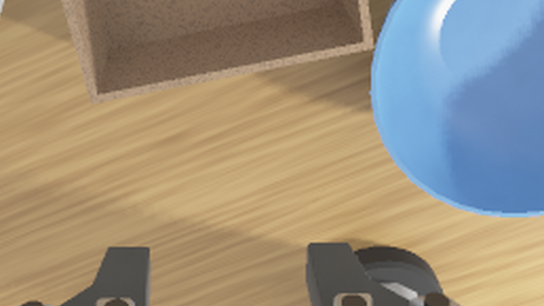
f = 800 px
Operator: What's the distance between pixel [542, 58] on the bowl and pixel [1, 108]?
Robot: about 33.9 centimetres
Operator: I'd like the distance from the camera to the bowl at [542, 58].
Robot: about 50.5 centimetres
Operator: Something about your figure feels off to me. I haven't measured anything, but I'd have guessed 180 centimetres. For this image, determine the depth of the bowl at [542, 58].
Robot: about 50.5 centimetres
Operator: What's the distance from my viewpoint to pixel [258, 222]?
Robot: about 55 centimetres
